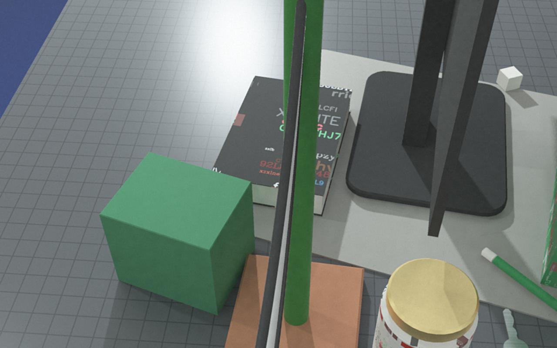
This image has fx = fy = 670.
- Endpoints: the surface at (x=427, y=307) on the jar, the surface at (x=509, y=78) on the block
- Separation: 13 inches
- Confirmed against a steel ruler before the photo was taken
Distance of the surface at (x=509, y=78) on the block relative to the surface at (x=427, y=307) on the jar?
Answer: 13 inches
